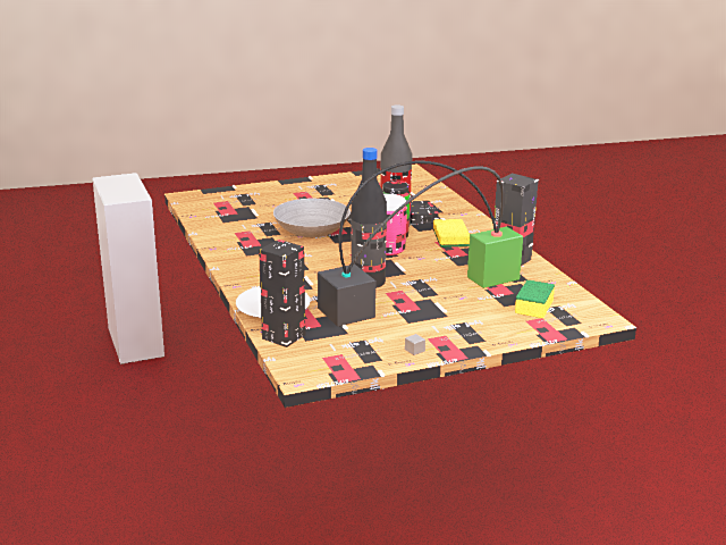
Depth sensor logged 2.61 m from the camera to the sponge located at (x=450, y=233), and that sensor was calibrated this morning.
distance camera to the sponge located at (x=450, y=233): 2.61 m.
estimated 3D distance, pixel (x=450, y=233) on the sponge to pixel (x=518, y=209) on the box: 0.24 m.
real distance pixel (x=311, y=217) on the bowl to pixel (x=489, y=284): 0.6 m.
